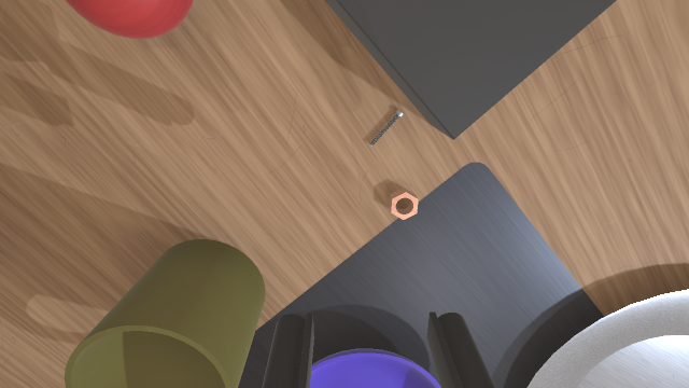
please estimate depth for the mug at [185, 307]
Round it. 17 cm
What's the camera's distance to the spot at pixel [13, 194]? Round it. 22 cm
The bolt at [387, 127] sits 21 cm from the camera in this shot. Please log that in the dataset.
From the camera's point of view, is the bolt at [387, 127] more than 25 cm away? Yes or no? no
